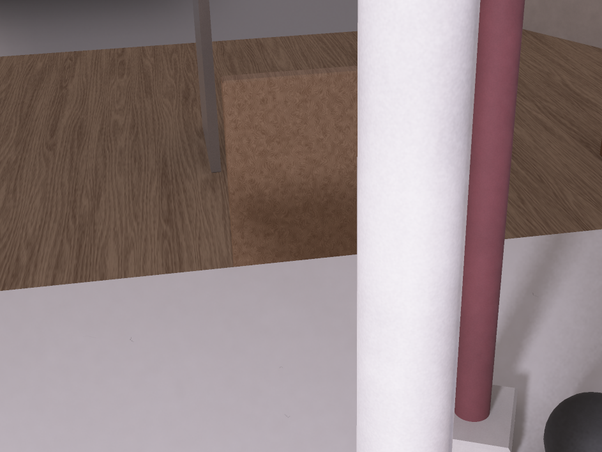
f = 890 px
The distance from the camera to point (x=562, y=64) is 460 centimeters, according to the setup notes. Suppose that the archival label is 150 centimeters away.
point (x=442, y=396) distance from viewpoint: 23.6 centimeters
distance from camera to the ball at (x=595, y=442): 54 centimeters
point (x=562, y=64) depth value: 460 centimeters
